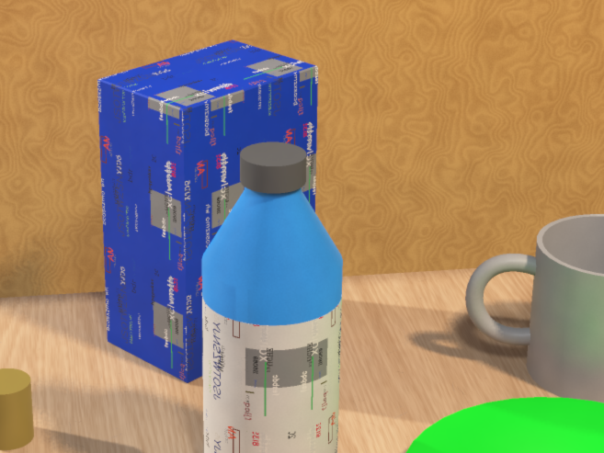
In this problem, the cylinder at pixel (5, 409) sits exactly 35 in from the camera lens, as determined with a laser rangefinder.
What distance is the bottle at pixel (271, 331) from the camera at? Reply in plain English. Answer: The camera is separated from the bottle at pixel (271, 331) by 31 in.
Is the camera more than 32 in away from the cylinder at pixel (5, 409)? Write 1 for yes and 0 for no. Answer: 1
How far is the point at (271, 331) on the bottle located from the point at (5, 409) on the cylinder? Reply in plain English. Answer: The direct distance between the point at (271, 331) on the bottle and the point at (5, 409) on the cylinder works out to 7 in.
